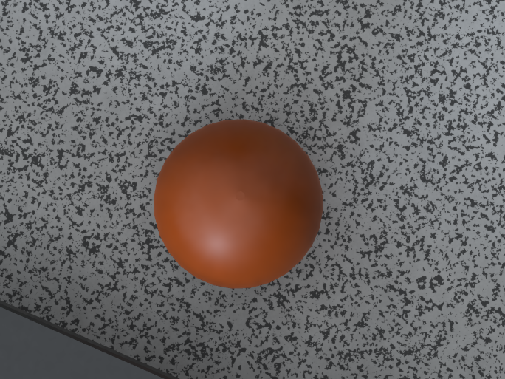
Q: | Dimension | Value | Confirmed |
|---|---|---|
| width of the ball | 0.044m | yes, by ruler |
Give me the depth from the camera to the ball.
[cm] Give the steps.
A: Physical size: about 4.4 cm (as stated)
Edges: (163, 243), (312, 164)
Size in pixels = sqrt((312 - 163)^2 + (243 - 164)^2) = 169 px
Focal length: about 1610 px
Depth = focal length * physical size / size in pixels = 1610 * 4.4 / 169 = 41.9 cm
